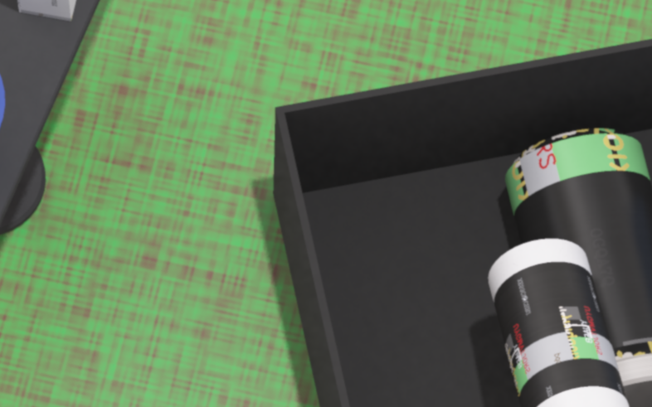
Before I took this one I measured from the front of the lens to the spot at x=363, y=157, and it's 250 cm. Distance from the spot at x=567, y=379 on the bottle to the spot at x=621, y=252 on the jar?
15 cm.

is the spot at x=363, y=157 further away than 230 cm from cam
Yes.

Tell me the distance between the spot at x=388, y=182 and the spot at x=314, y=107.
15 cm.

